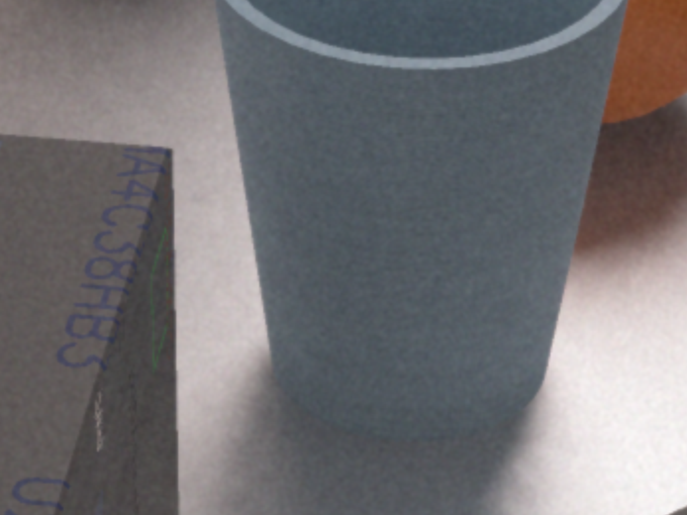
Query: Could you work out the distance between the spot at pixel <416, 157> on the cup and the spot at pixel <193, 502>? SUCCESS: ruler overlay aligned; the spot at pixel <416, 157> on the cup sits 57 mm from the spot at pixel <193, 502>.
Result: 57 mm
